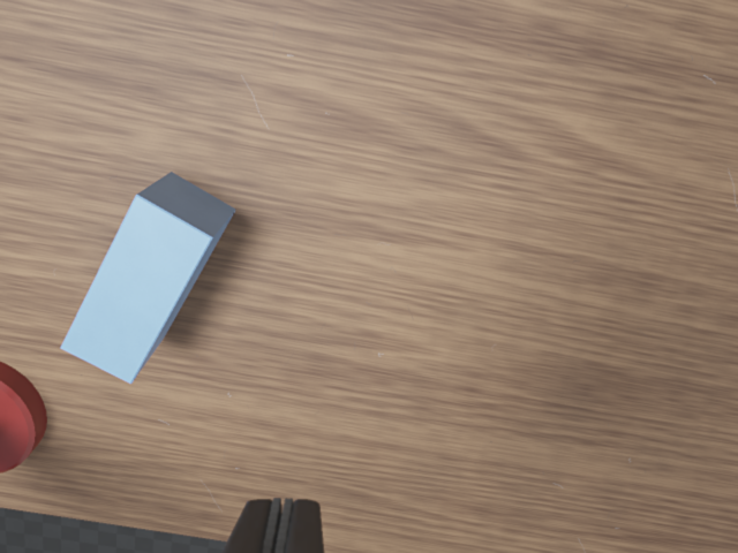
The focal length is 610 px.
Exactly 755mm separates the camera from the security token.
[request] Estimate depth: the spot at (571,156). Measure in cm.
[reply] 37
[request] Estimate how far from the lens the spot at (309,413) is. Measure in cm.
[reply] 44
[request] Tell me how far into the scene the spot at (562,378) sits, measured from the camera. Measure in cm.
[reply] 42.7
